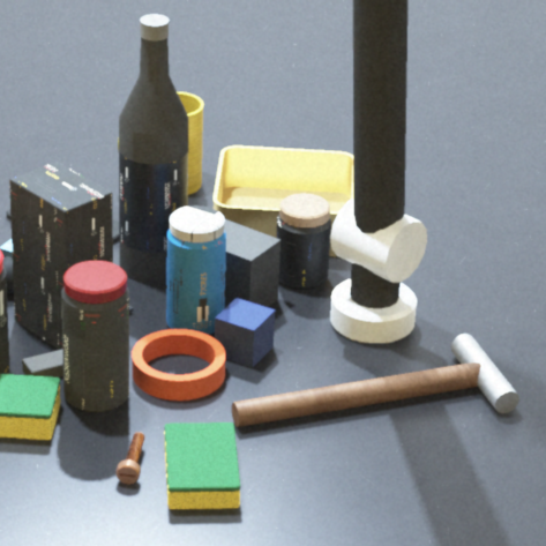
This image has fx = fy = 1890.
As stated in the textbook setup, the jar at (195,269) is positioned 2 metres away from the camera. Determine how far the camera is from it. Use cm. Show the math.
Depth = 200.0 cm (given)
So the depth is 200.0 cm.
